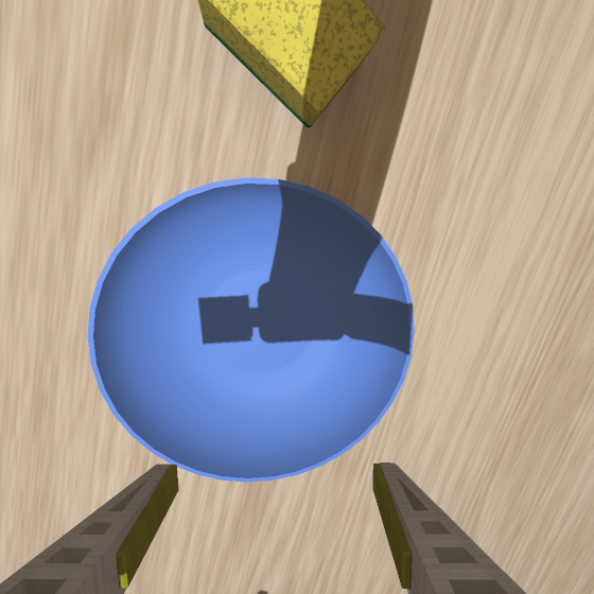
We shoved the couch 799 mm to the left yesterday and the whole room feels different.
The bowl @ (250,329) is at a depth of 248 mm.
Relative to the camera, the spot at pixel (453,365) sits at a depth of 284 mm.
